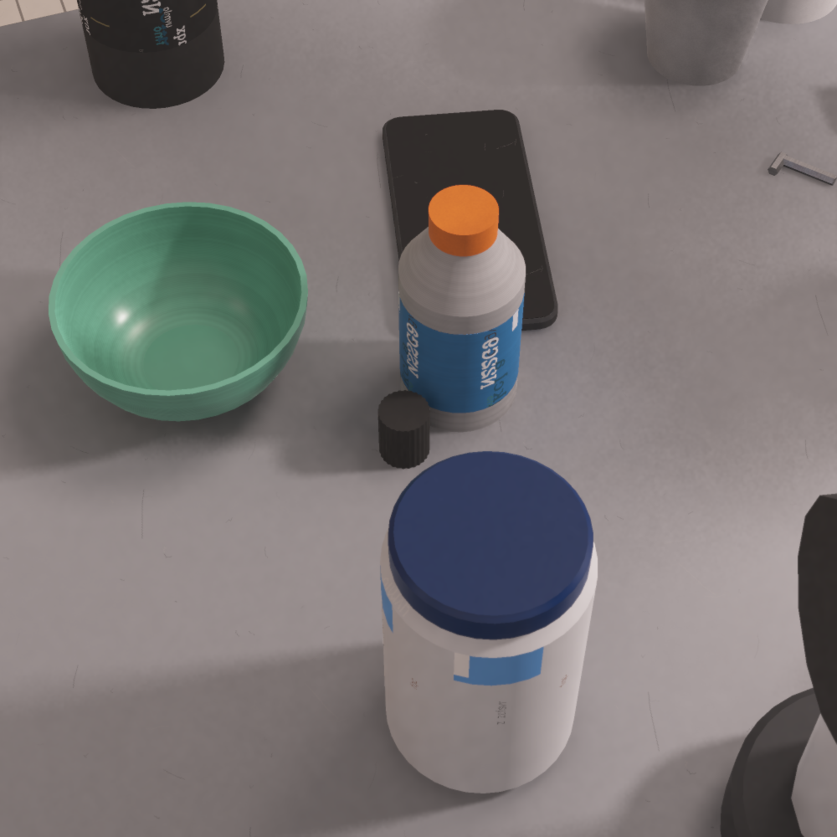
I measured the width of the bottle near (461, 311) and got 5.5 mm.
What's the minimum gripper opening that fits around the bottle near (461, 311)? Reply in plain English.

About 5.5 cm, going by the photo. Is 5.5 mm a typo?

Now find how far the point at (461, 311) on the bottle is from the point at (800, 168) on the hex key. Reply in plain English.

approx 26.8 cm

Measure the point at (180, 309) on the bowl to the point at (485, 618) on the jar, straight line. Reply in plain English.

Close to 31.9 cm.

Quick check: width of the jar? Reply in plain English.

I'd say 7.5 cm.

